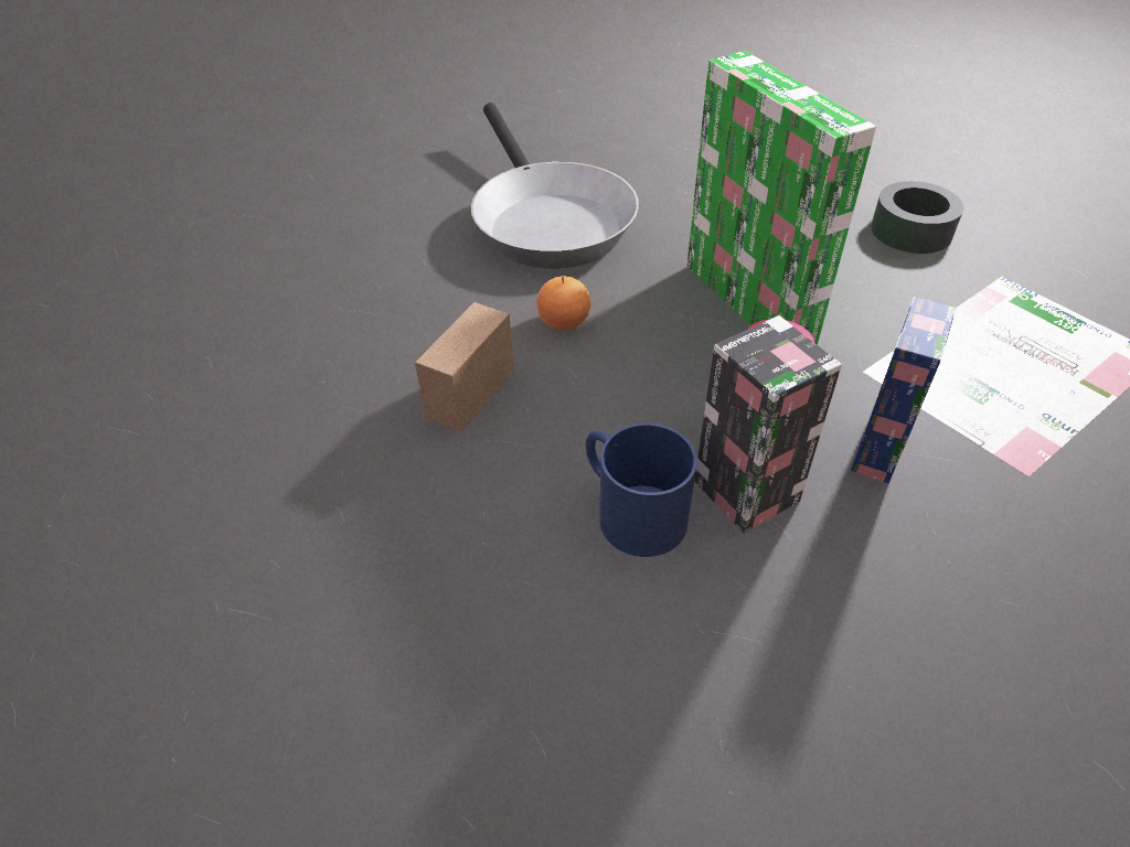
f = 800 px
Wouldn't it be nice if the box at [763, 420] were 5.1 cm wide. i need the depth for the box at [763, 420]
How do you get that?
Real span ≈ 10.9 cm
Endpoints: (705, 407), (818, 442)
Span in pixels = √((818 − 705)² + (442 − 407)²) = 118 px
Distance from the camera = focal length × real span ÷ span in pixels = 800 × 10.9 ÷ 118 = 73.9 cm
